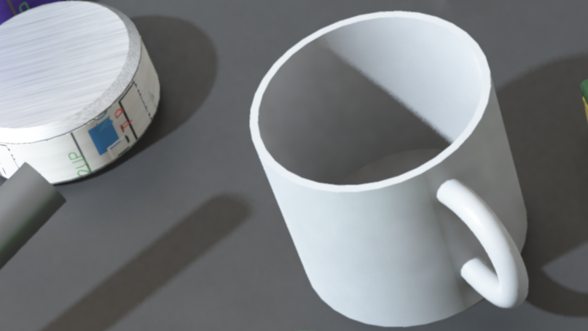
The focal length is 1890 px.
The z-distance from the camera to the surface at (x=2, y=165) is 81.3 centimetres.
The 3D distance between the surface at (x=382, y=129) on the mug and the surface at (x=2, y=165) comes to 17 centimetres.
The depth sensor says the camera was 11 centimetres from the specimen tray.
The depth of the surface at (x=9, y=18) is 86.8 centimetres.
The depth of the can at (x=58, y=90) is 80.3 centimetres.
